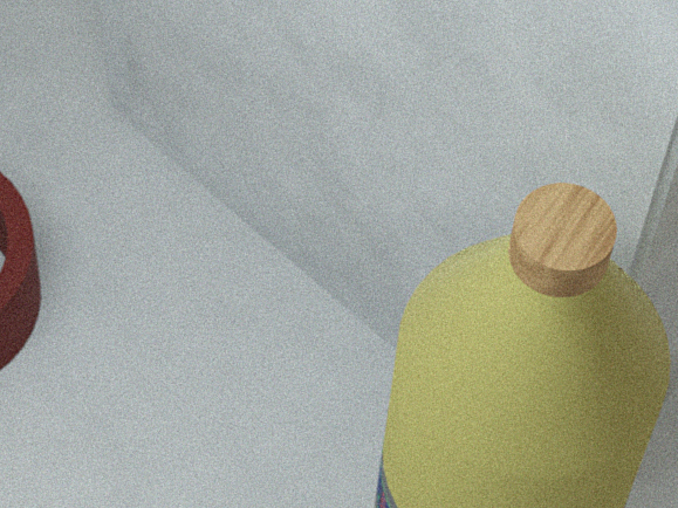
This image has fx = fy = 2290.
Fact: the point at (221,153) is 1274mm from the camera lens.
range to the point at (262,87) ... 1182mm.
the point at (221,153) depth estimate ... 1274mm.
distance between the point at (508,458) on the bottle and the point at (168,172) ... 468mm.
